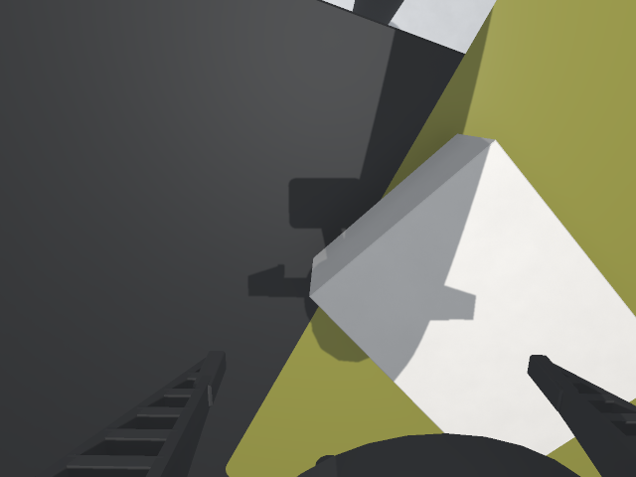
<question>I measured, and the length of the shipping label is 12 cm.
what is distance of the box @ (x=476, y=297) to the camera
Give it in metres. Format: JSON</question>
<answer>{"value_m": 0.316}</answer>
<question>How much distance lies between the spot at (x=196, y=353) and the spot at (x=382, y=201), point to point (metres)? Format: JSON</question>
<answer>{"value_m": 0.24}</answer>
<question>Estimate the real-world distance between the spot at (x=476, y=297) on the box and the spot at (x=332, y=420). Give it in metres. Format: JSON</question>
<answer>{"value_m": 0.228}</answer>
